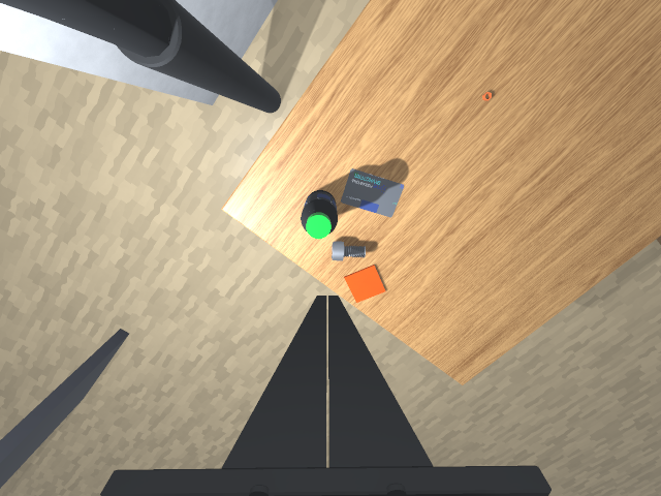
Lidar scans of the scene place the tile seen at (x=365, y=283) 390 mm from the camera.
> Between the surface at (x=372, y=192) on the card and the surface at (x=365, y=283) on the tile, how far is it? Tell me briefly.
Straight line: 124 mm.
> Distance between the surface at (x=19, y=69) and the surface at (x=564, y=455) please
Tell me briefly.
2708 mm
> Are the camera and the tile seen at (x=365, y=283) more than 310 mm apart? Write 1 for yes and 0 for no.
1
